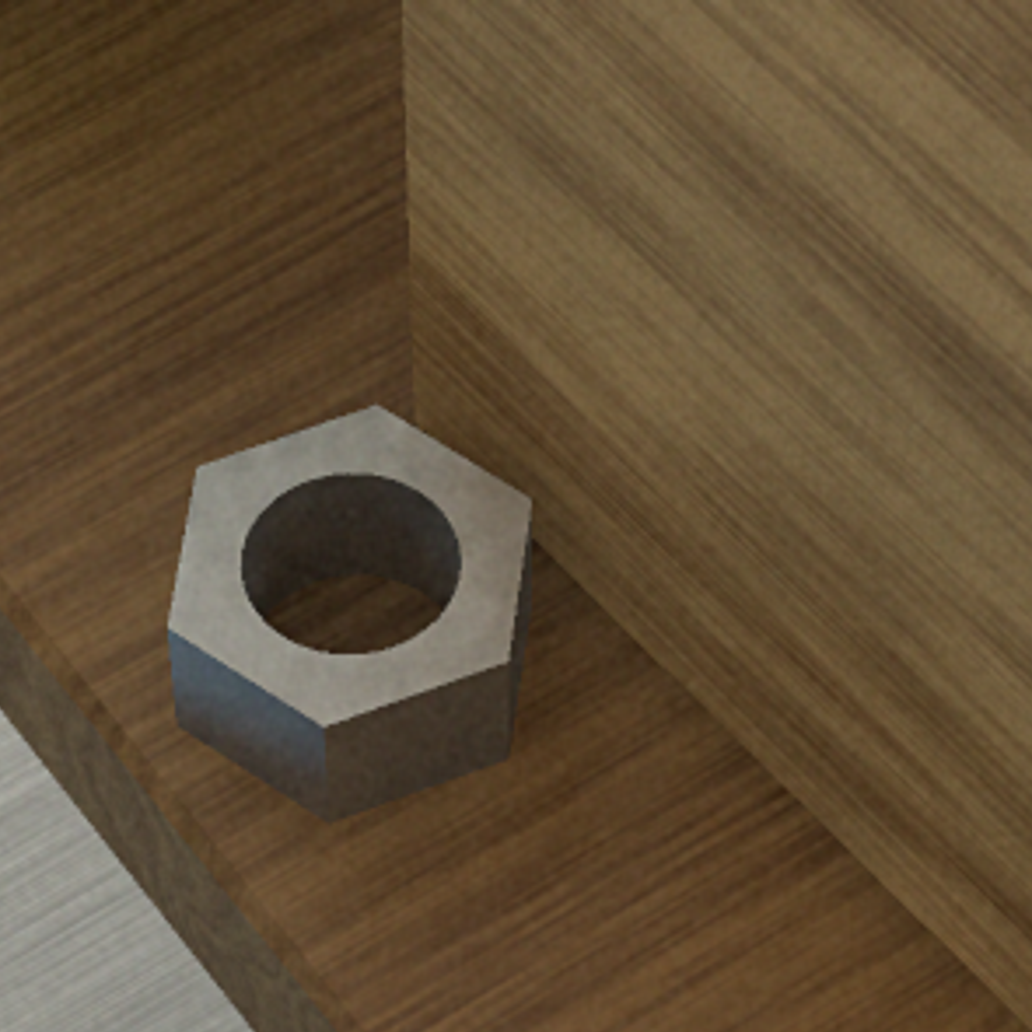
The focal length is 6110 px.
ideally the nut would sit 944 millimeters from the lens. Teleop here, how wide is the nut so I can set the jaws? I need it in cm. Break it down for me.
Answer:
Distance from the camera ≈ 68.5 cm
Edge pixels: (177, 588), (527, 638)
Apparent size = sqrt((527 - 177)^2 + (638 - 588)^2) = 354 px
True size = distance from the camera * apparent size / focal length = 68.5 * 354 / 6110 = 4.0 cm
